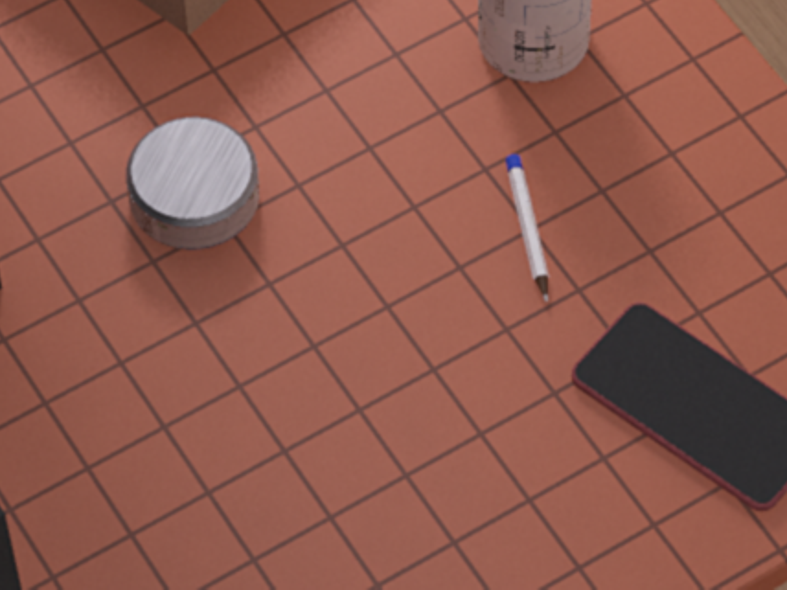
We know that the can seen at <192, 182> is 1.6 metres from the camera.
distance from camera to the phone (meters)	1.5
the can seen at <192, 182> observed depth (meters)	1.6
